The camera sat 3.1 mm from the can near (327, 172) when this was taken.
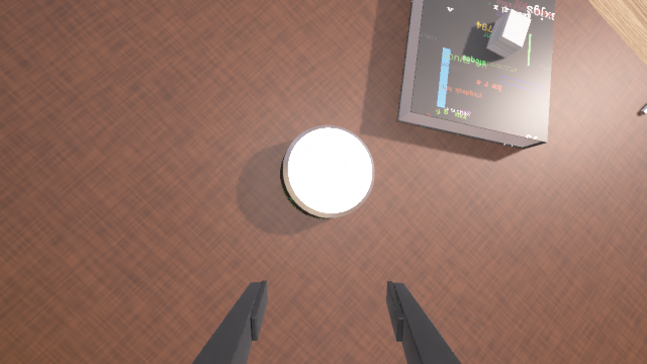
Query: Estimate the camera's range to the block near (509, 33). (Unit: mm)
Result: 365 mm
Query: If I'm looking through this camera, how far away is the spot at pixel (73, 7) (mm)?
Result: 343 mm
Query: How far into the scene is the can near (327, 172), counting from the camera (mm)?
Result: It looks closer to 336 mm, so I'd double-check that 3.1 mm.
